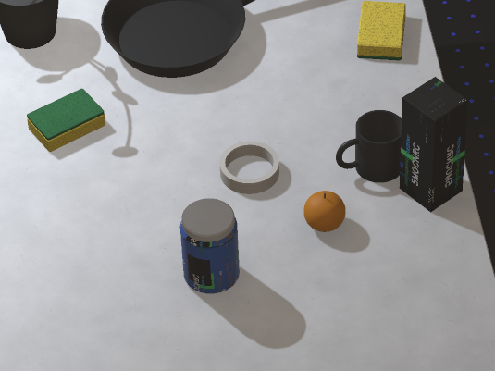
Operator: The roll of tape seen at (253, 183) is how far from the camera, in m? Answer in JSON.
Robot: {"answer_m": 3.23}
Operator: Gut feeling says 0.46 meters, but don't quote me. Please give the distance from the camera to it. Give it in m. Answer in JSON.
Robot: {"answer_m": 3.23}
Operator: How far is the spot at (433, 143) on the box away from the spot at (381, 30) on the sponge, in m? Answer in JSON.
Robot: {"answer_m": 0.41}
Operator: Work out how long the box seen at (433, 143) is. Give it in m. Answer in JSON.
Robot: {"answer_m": 0.21}
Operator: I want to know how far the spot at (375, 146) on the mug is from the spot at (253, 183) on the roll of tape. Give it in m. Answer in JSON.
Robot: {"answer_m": 0.2}
